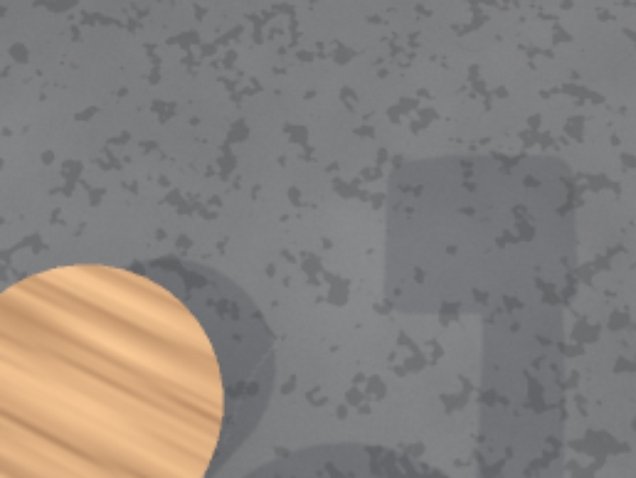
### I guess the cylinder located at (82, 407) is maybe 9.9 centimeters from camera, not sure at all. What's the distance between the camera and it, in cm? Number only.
10.7

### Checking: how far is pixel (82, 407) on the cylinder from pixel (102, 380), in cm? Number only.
0.5

